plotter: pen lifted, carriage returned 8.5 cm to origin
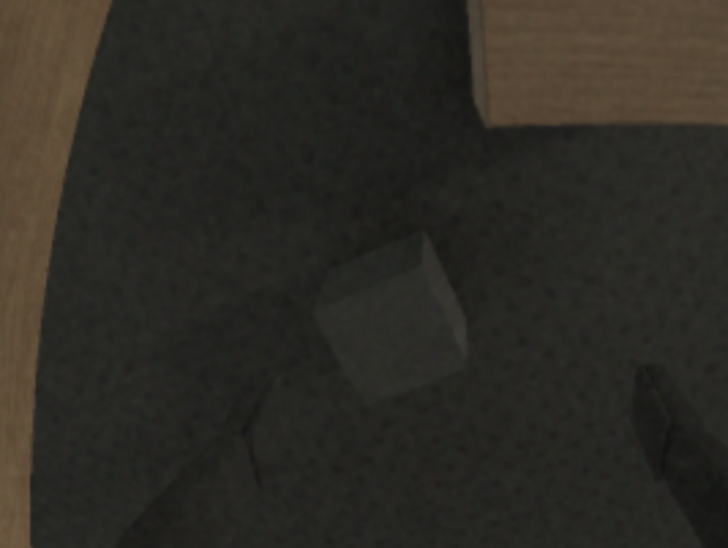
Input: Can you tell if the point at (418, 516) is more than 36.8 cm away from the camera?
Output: No
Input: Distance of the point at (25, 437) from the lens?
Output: 125.9 cm
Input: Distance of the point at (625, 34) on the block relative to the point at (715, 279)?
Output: 11.6 cm
